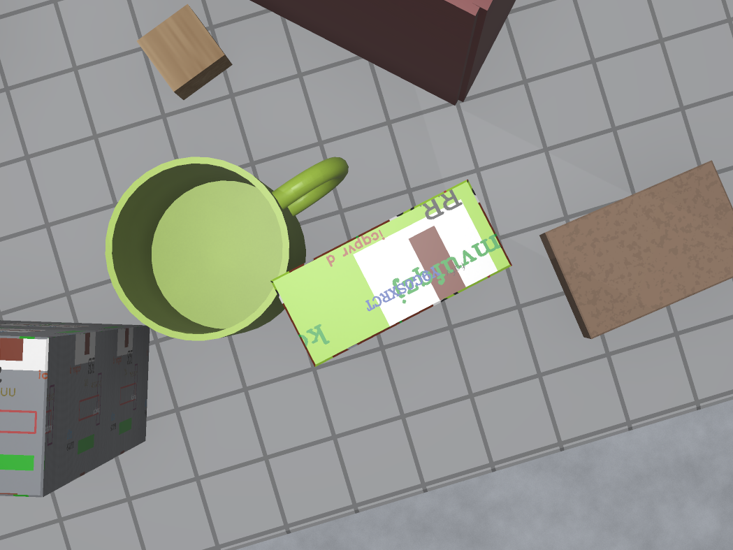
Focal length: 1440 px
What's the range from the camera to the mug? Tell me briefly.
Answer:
The mug sits 0.748 m from the camera.
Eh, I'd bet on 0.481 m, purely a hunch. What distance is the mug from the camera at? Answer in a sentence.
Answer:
Relative to the camera, the mug sits at a depth of 0.748 m.
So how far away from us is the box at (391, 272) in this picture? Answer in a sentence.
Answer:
Seen from the camera, the box at (391, 272) lies at a depth of 0.559 m.
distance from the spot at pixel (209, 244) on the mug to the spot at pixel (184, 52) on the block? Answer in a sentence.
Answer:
In the real scene, the spot at pixel (209, 244) on the mug and the spot at pixel (184, 52) on the block are separated by 0.099 m, point to point.
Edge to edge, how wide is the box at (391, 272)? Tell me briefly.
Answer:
The box at (391, 272) has a width of 0.037 m.
